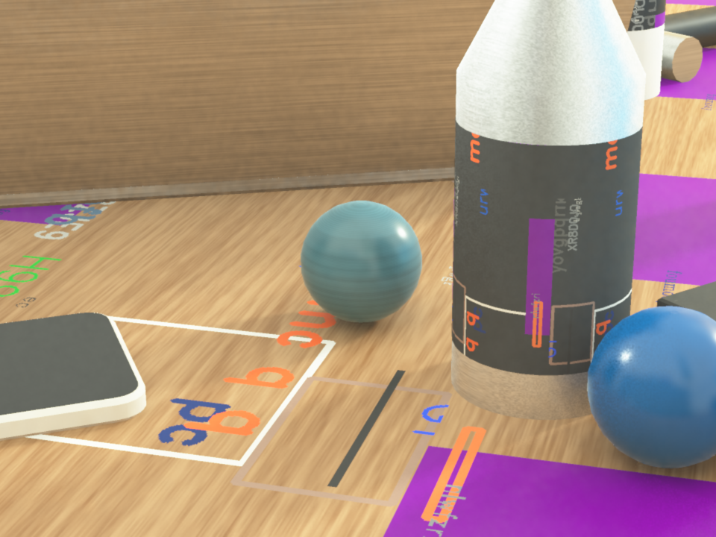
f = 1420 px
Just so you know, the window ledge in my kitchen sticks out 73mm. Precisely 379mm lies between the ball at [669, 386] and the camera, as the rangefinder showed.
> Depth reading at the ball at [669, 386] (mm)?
379mm
